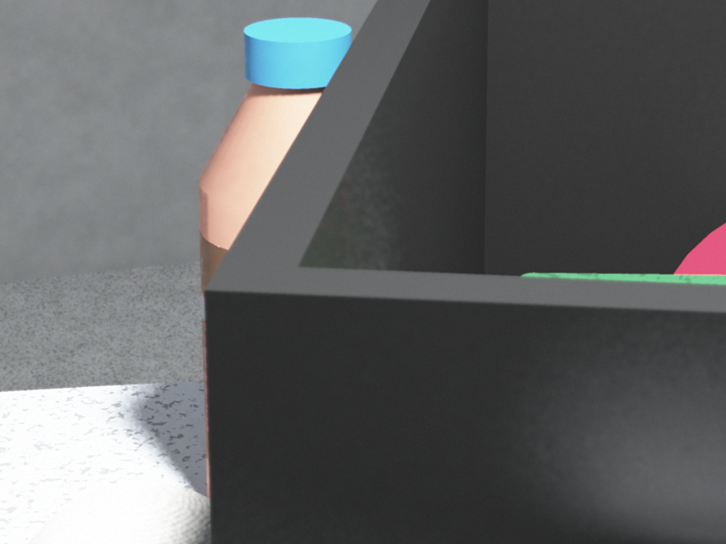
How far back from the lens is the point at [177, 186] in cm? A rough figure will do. 350cm, roughly.
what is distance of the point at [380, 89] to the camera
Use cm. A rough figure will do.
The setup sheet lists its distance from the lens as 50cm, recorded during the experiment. It's 50cm, as stated.
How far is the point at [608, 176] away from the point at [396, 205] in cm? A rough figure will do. I get 27cm.
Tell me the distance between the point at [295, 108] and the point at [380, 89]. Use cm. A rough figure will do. 17cm
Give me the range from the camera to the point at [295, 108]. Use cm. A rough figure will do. It's 67cm away.
